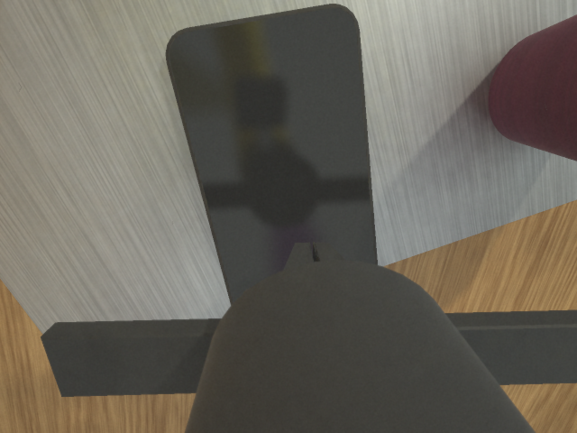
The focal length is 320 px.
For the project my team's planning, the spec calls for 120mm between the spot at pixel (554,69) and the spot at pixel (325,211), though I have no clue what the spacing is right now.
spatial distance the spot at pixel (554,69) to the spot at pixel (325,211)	96mm
